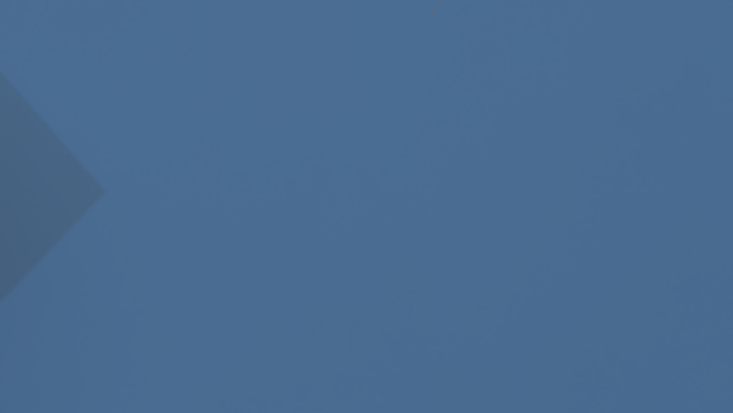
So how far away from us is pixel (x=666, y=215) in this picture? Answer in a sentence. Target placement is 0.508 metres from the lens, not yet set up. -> Seen from the camera, pixel (x=666, y=215) lies at a depth of 0.235 metres.
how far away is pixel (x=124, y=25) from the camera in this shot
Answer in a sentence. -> Measured from the camera, pixel (x=124, y=25) is 0.22 metres away.
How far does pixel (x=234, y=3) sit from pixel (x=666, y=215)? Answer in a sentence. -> A straight line from pixel (x=666, y=215) to pixel (x=234, y=3) would be 0.083 metres long.
